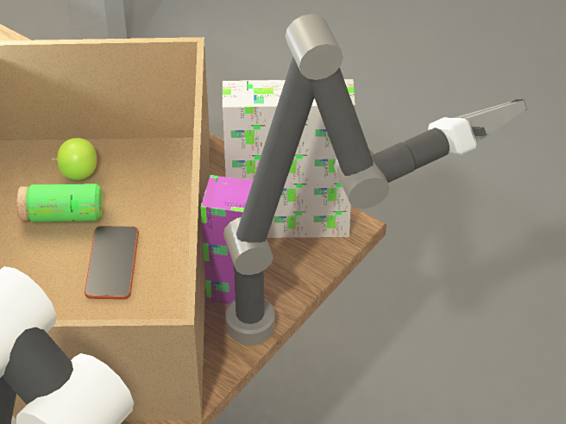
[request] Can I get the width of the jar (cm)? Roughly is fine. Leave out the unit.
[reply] 6
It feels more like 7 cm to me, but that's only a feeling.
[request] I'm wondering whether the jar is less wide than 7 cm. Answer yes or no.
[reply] yes
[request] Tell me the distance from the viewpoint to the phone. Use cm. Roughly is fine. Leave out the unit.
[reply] 217
